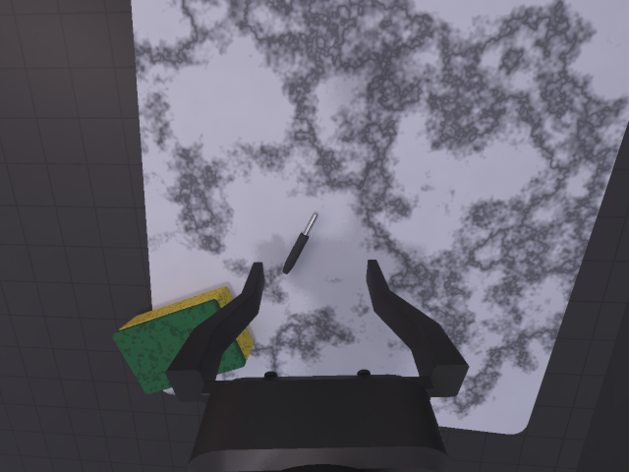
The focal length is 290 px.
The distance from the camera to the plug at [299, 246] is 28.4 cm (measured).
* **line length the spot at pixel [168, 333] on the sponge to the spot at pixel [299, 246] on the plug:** 15.4 cm
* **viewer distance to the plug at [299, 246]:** 28.4 cm
